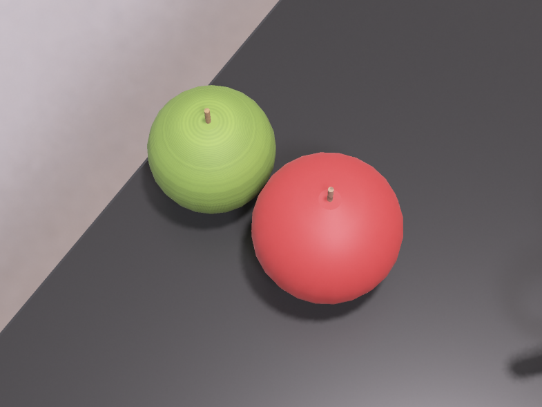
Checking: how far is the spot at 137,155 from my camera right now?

1.52 m

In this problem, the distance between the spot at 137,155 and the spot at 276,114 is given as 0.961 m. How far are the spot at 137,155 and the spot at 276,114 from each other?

0.961 m

